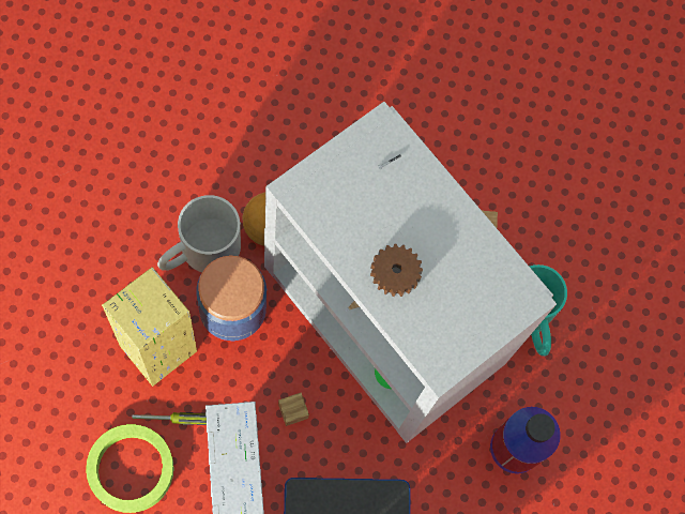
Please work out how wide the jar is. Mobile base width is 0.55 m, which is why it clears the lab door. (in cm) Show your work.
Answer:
Depth ≈ 151.5 cm
Opposite edges: (197, 298), (265, 298)
Apparent span = 265 − 197 = 68 px
Focal length ≈ 1330 px
Physical span = depth × apparent span / focal length = 151.5 × 68 / 1330 = 7.7 cm
